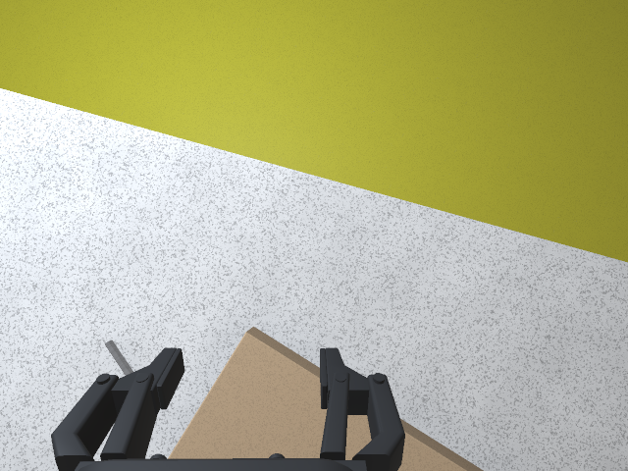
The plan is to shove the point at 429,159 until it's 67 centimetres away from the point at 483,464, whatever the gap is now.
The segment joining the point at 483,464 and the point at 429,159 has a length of 114.7 centimetres.
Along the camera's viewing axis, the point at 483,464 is 25.9 centimetres out.
